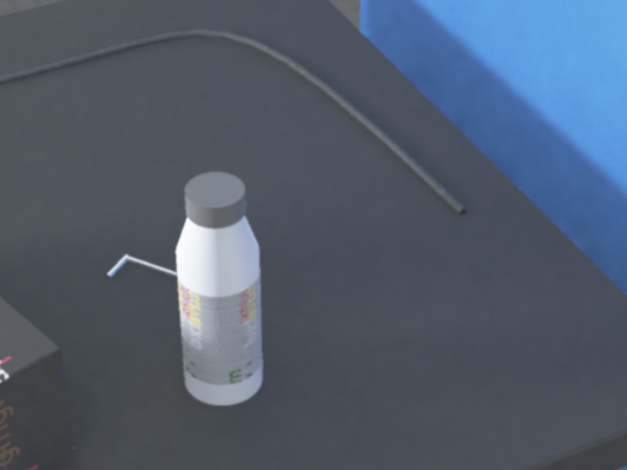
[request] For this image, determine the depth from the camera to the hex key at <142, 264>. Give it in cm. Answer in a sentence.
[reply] The hex key at <142, 264> has a depth from the camera of 95.9 cm.
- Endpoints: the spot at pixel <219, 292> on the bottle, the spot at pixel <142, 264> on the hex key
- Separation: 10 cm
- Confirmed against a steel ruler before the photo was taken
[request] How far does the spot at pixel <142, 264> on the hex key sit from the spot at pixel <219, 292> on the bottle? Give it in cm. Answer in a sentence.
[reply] The 3D distance between the spot at pixel <219, 292> on the bottle and the spot at pixel <142, 264> on the hex key comes to 10 cm.
